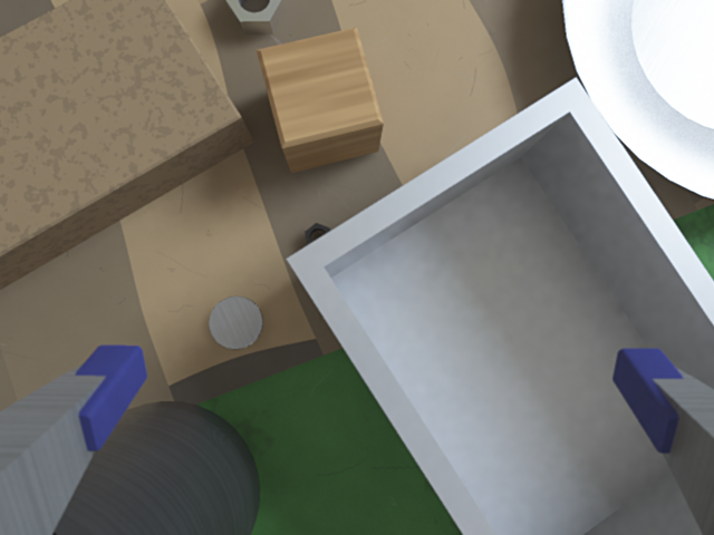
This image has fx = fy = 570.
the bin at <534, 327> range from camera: 22 cm
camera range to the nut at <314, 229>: 22 cm
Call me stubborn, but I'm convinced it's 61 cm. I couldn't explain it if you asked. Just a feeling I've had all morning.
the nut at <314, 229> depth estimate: 22 cm
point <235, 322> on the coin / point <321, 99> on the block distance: 9 cm
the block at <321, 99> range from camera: 19 cm
